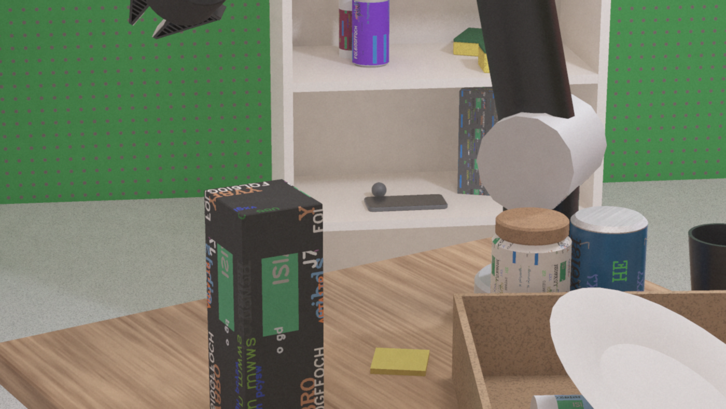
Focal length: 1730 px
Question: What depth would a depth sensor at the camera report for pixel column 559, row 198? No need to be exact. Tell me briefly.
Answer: Estimated at 151 cm.

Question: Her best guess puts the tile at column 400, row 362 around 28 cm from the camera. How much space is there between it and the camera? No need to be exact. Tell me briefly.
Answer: 148 cm.

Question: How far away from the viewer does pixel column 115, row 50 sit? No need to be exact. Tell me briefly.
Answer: 395 cm, roughly.

